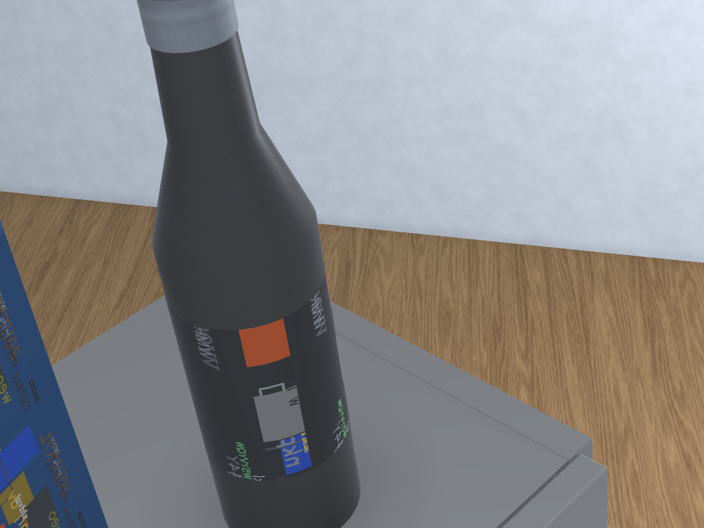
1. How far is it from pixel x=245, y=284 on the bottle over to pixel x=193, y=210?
About 31 millimetres
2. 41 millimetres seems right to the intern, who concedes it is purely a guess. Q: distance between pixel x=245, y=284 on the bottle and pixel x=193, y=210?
About 31 millimetres
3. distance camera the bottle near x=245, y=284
About 395 millimetres
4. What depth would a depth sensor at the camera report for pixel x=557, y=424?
About 510 millimetres
